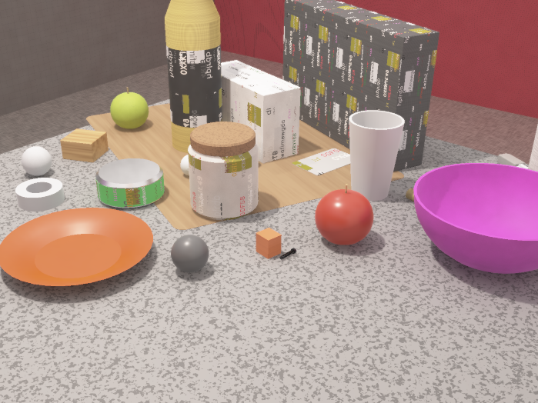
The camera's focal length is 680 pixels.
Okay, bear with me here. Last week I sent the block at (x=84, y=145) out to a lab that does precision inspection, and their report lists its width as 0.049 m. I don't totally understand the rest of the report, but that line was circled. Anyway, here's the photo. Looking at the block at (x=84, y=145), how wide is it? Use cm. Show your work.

Real span ≈ 4.9 cm (as stated)
Answer: 4.9 cm
